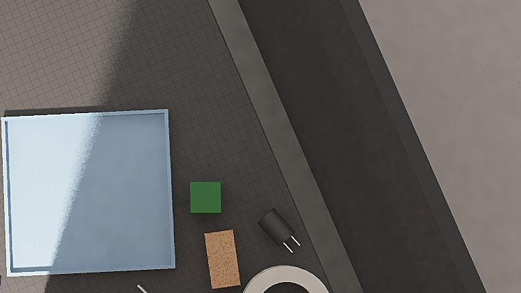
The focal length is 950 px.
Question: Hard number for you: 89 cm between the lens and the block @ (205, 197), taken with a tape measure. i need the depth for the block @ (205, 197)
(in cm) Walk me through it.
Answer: Distance = 89.0 cm (your figure)
There's nothing to calculate: the depth is 89.0 cm.
